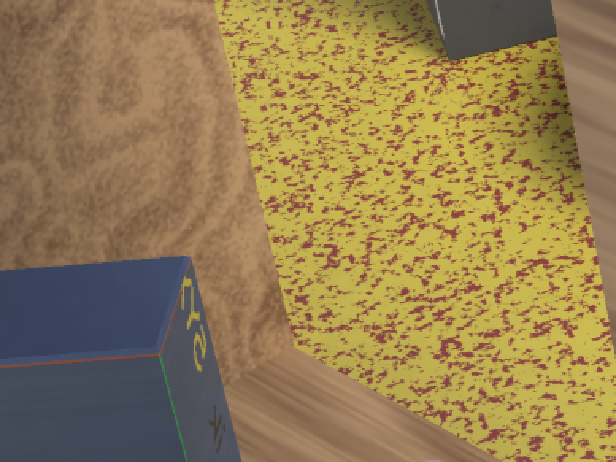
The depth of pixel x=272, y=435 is 722 mm.
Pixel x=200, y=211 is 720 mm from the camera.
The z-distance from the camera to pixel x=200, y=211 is 720 mm.
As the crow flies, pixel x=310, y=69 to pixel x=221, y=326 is 145 mm.
